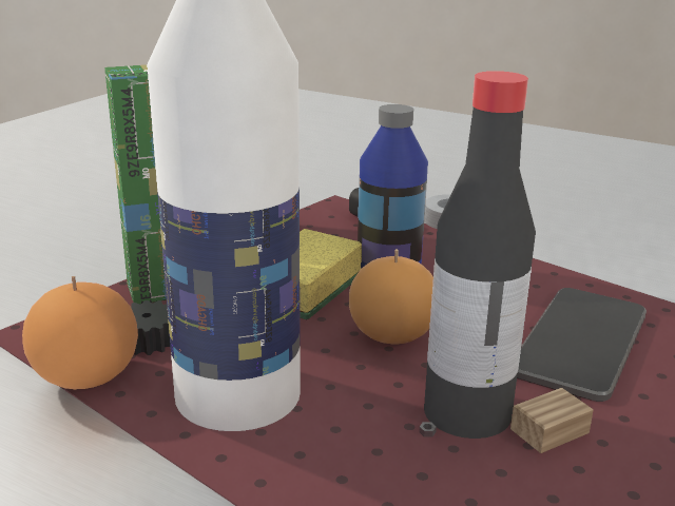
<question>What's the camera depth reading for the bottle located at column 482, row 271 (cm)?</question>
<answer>Maybe 48 centimetres.</answer>
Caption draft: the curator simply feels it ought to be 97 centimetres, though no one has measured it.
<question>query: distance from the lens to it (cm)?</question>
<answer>Maybe 48 centimetres.</answer>
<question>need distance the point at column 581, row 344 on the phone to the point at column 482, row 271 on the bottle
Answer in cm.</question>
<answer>Close to 18.8 centimetres.</answer>
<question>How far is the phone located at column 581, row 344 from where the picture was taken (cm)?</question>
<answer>62.5 centimetres.</answer>
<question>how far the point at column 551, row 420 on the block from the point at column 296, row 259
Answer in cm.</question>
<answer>It's about 19.1 centimetres.</answer>
